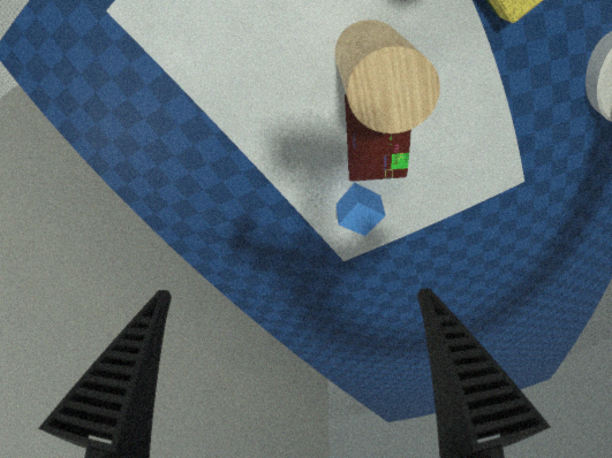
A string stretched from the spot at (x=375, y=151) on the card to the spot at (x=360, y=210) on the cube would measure 52 mm.
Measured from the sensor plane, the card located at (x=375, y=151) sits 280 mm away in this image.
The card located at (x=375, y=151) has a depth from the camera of 280 mm.
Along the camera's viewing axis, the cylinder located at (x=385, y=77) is 161 mm out.
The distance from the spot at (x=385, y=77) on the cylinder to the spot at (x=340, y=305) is 350 mm.
